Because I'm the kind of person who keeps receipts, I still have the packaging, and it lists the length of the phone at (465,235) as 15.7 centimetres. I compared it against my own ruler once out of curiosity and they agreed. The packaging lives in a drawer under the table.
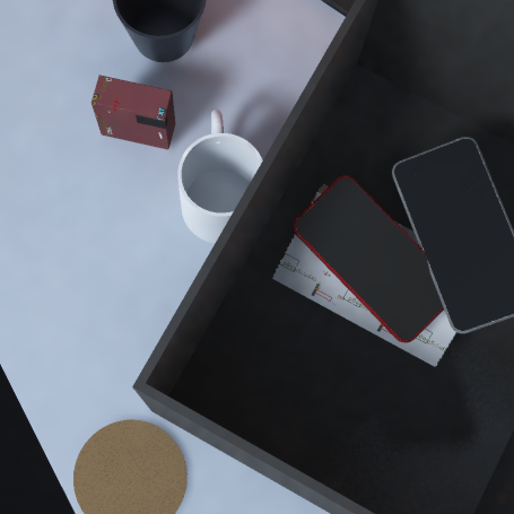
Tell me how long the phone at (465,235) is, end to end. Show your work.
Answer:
Actual span = 15.7 cm (given)
There's nothing to calculate: the length is 15.7 cm.
